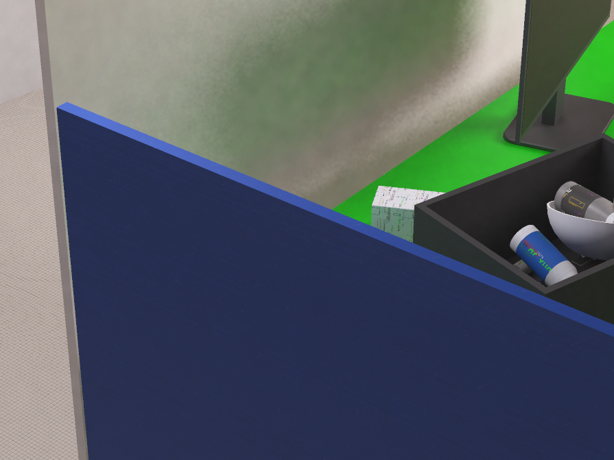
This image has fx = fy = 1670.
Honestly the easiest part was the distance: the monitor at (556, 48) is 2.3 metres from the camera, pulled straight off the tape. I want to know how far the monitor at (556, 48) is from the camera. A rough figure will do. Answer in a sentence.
In camera coordinates, the monitor at (556, 48) has a depth of 2.3 metres.
